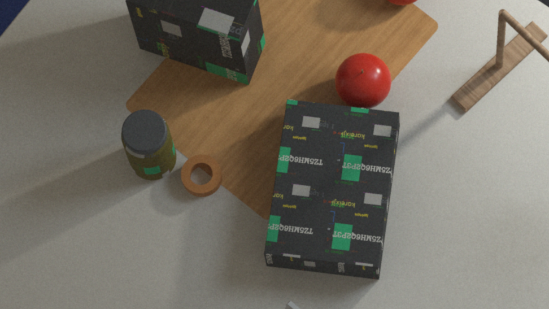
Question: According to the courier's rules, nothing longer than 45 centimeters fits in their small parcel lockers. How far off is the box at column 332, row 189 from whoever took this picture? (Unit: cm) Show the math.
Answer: Actual size ≈ 23.0 cm
Opposite edges: (320, 272), (343, 106)
Apparent size = √((343 − 320)² + (272 − 106)²) = 168 px
Focal length ≈ 2730 px
Depth = focal length × actual size / apparent size = 2730 × 23.0 / 168 = 373.8 cm
